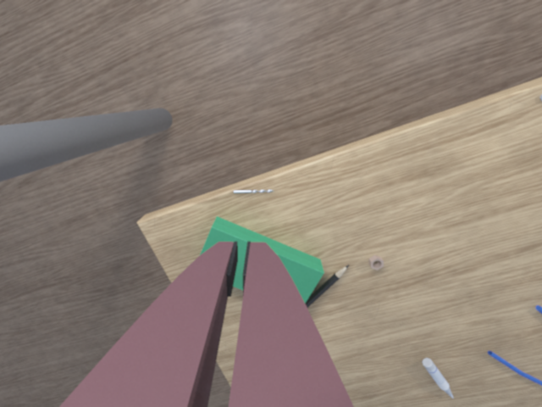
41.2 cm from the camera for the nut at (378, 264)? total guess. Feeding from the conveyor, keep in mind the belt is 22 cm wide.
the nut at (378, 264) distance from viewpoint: 37.5 cm
